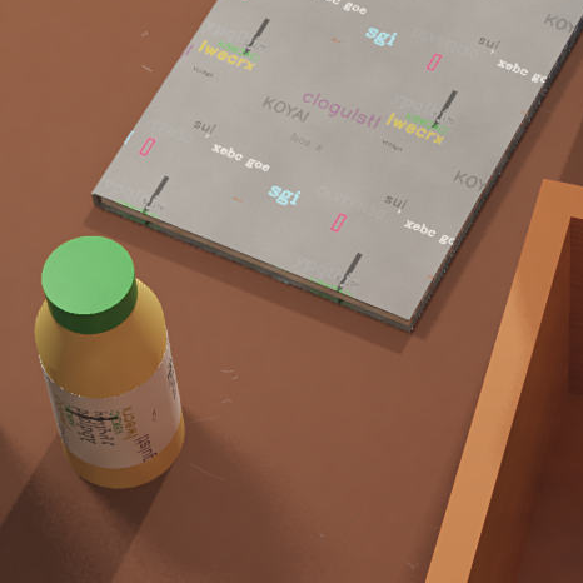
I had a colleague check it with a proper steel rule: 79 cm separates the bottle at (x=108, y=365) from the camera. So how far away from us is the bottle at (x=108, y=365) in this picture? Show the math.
Depth ~ 79.0 cm (as stated)
So the depth is 79.0 cm.
